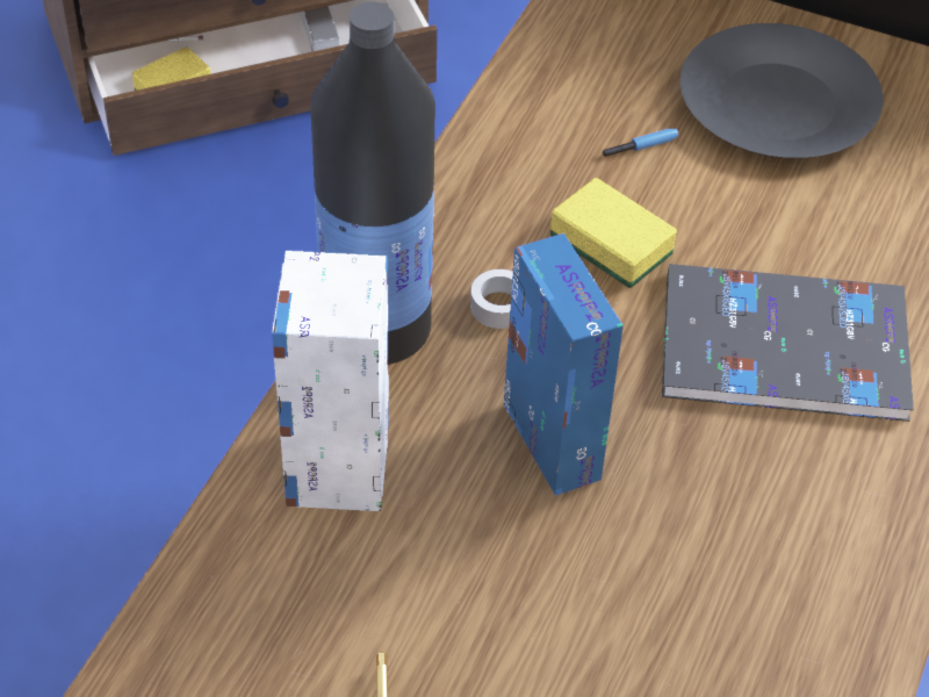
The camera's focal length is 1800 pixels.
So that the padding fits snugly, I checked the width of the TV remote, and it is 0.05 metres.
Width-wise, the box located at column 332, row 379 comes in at 0.08 metres.
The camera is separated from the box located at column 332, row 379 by 1.21 metres.
